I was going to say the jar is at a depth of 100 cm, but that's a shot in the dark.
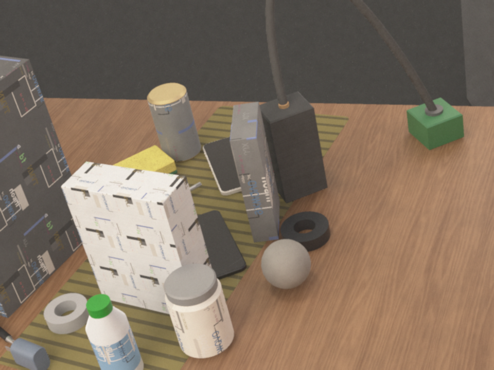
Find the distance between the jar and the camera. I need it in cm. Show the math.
True span ~ 7.0 cm
Endpoints: (171, 318), (225, 303)
Apparent span = sqrt((225 - 171)**2 + (318 - 303)**2) = 56 px
Focal length ~ 920 px
Distance = focal length * true span / apparent span = 920 * 7.0 / 56 = 115.0 cm
